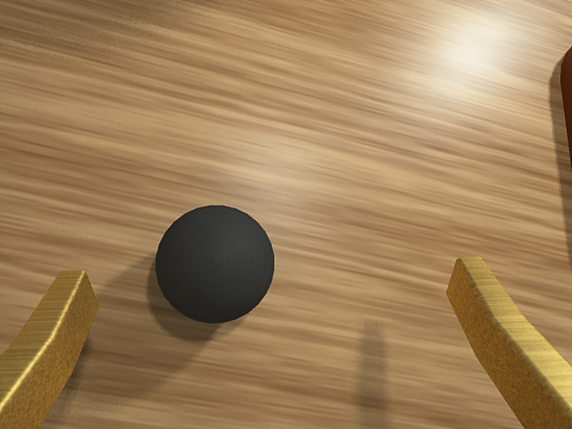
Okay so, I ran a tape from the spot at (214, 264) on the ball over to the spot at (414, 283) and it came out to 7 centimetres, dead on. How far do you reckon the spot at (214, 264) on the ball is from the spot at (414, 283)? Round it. 7 centimetres
